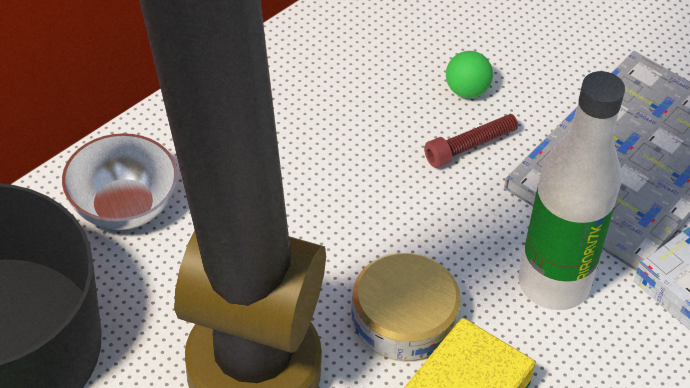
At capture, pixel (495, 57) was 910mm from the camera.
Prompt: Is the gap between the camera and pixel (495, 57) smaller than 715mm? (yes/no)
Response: No

